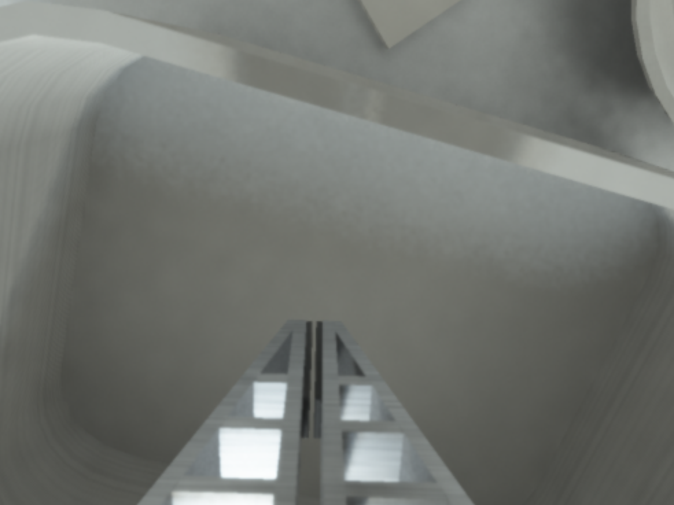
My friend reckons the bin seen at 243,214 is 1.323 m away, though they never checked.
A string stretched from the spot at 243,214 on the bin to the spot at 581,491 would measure 0.147 m.
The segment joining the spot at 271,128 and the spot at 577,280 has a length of 0.112 m.
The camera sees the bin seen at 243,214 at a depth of 0.172 m.
